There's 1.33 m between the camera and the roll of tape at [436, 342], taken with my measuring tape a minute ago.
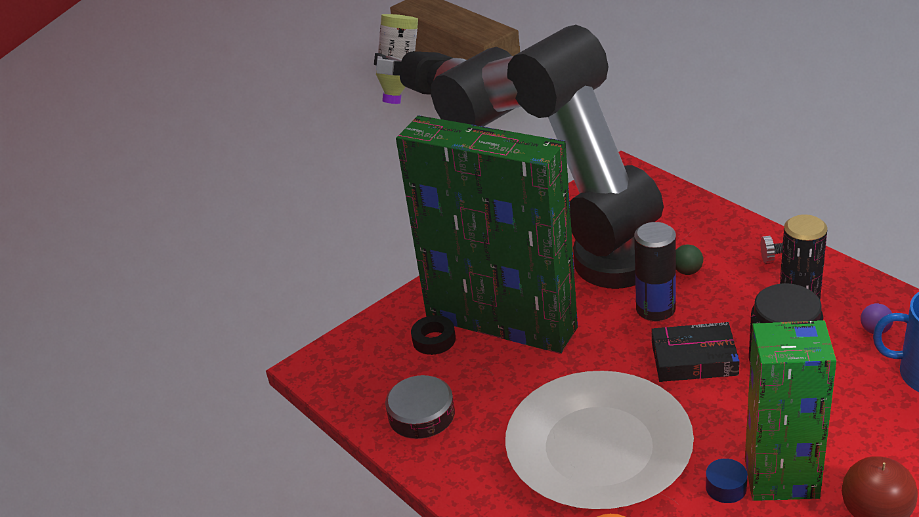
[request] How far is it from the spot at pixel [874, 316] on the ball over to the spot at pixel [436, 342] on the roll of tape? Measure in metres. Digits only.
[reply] 0.49
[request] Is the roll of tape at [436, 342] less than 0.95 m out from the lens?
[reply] No
